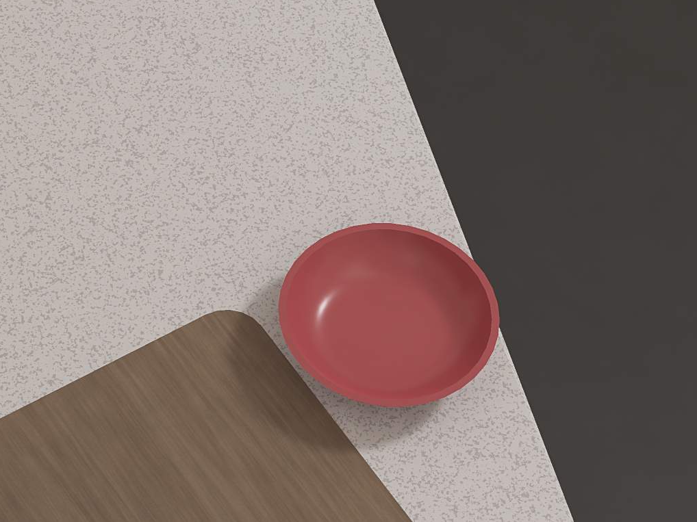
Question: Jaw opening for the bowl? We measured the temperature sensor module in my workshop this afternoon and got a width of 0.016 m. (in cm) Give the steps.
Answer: Distance ≈ 93.8 cm
Endpoints: (278, 300), (498, 329)
Apparent size = √((498 − 278)² + (329 − 300)²) = 222 px
Focal length ≈ 2470 px
Physical size = distance × apparent size / focal length = 93.8 × 222 / 2470 = 8.4 cm
